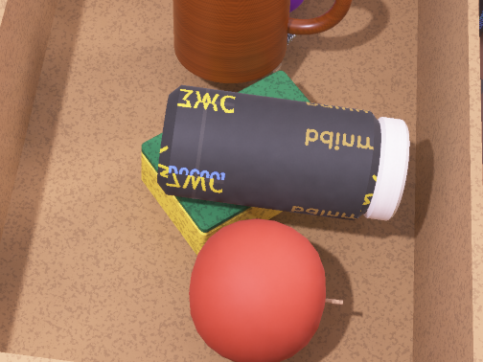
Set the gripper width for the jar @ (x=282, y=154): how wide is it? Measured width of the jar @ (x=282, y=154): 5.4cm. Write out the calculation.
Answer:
Actual size = 5.4 cm (from the question)
No estimate is needed, so the answer is 5.4 cm.
